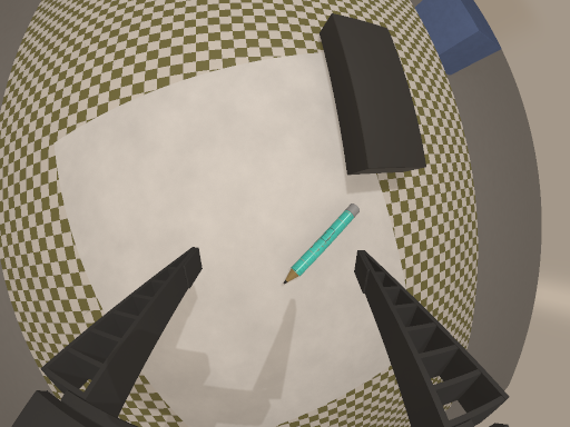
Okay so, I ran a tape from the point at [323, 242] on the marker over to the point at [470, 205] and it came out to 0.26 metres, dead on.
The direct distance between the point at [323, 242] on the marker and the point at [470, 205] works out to 0.26 metres.
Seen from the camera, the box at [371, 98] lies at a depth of 0.19 metres.
